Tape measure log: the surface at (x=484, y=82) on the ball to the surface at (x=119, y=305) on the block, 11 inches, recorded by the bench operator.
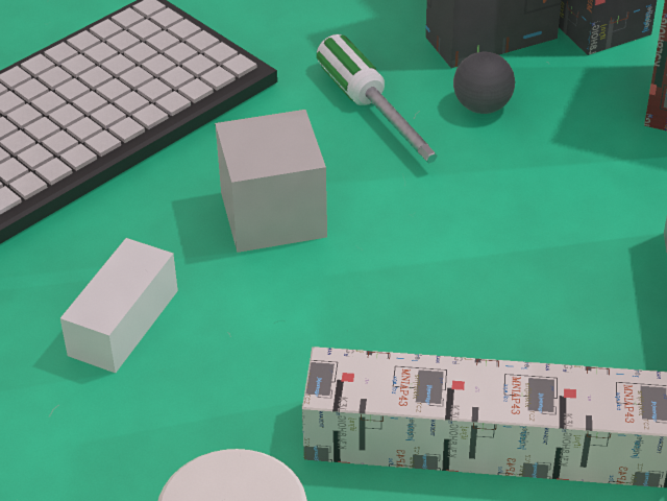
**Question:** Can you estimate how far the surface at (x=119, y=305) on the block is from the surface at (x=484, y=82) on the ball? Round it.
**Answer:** 11 inches.

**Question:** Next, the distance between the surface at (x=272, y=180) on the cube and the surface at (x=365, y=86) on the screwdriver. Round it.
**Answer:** Around 6 inches.

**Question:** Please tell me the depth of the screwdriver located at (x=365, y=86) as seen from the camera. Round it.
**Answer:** Around 38 inches.

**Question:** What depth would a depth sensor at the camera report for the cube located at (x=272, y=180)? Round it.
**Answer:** Around 33 inches.

